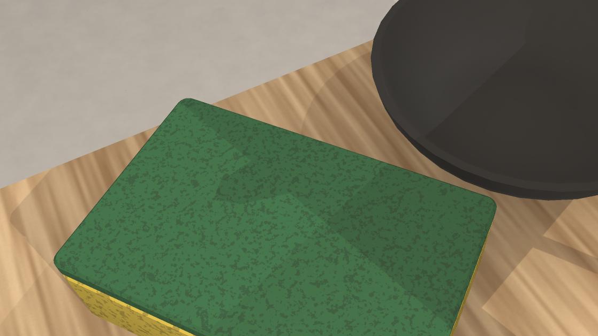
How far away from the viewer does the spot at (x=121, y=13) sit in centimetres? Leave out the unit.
171
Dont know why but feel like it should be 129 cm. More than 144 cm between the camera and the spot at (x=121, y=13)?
Yes.
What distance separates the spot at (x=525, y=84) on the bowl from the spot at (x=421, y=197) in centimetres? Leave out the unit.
9
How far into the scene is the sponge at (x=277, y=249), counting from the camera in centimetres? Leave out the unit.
18
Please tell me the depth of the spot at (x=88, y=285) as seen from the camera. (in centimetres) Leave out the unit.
18
